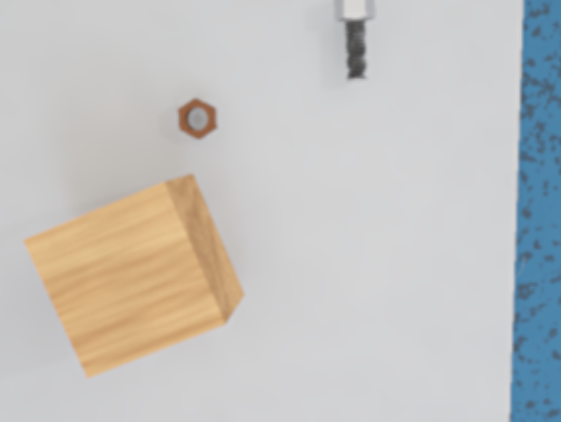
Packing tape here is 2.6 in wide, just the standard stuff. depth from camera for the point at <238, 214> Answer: 15.7 in, roughly.
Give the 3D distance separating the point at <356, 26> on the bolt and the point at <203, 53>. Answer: About 2.8 in apart.
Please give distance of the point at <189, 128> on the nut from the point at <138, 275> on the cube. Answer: I get 3.1 in.
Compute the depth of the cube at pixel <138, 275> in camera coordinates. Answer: Maybe 13.5 in.
